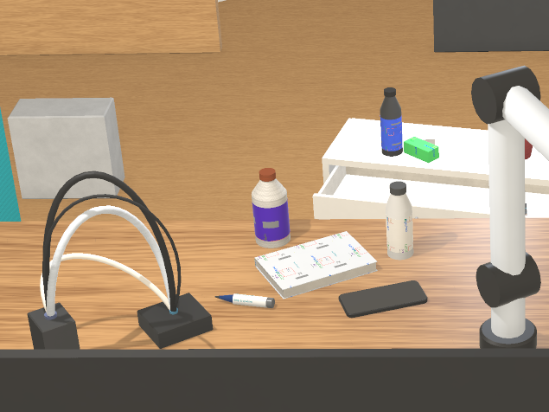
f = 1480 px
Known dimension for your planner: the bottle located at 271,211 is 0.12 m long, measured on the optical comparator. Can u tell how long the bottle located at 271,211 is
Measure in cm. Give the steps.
Real size ~ 12.0 cm (given)
No estimate is needed, so the answer is 12.0 cm.
